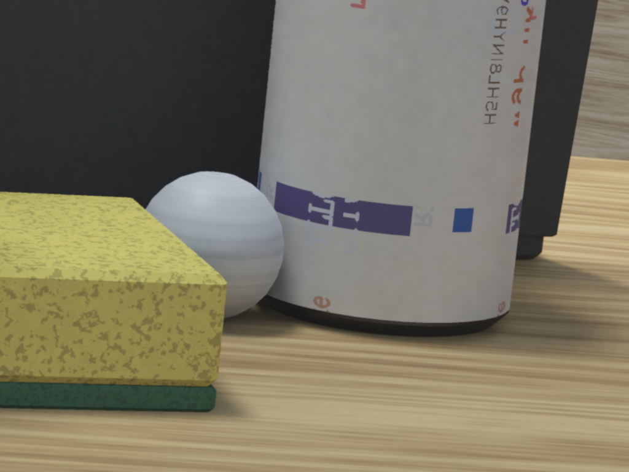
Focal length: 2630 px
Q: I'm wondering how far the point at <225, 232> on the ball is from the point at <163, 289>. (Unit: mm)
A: Straight line: 87 mm.
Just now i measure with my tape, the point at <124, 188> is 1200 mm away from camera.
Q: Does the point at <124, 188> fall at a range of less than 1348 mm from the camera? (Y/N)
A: Y
